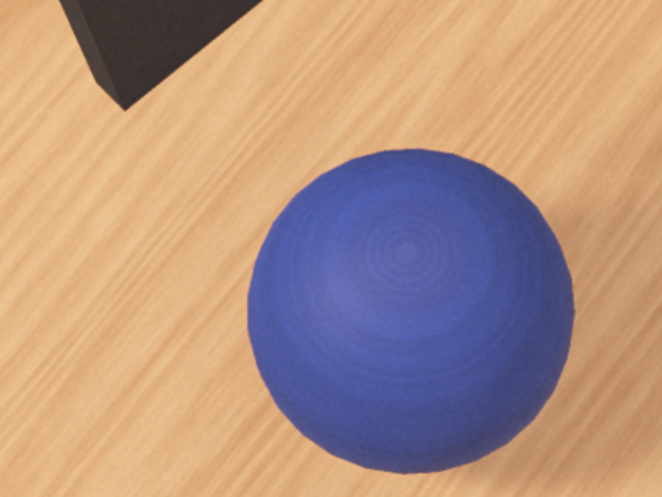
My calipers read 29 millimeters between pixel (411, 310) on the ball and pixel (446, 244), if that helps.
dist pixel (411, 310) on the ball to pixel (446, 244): 29 millimeters
